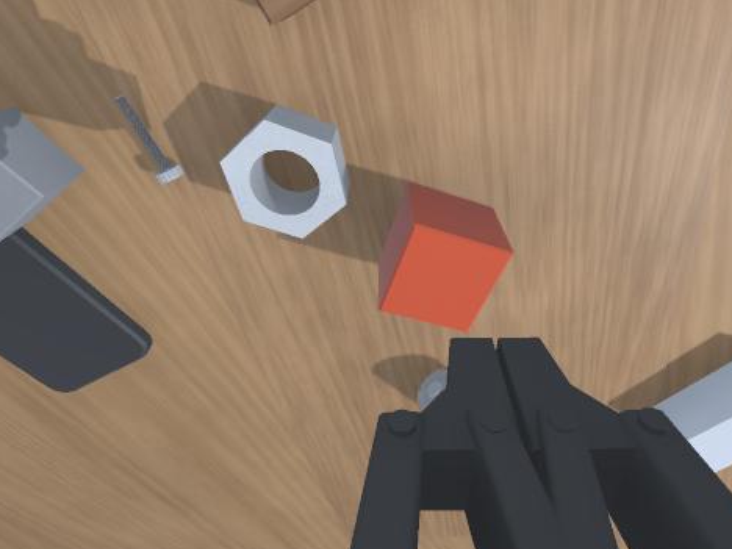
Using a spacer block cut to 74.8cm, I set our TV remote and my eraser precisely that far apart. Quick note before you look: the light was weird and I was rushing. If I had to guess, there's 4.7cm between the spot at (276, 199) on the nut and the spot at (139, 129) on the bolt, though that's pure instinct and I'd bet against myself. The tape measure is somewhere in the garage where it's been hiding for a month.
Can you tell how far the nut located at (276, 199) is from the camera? The camera sees the nut located at (276, 199) at a depth of 16.6cm.
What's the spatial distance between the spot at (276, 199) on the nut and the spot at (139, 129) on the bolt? The Euclidean distance from the spot at (276, 199) on the nut to the spot at (139, 129) on the bolt measures 5.2cm.
